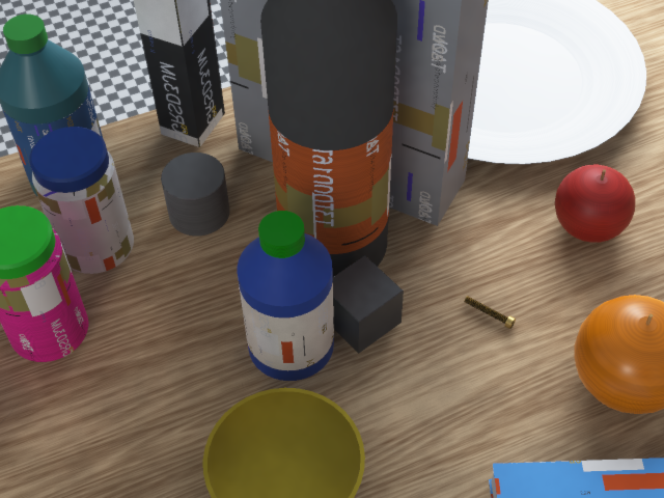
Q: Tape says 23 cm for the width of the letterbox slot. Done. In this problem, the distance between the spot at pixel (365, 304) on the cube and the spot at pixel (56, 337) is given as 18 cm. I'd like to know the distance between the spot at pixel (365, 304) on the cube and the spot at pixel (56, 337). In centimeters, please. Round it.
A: 18 cm.
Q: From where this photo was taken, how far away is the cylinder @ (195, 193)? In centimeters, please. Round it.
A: 65 cm.
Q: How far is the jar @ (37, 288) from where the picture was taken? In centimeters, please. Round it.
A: 56 cm.
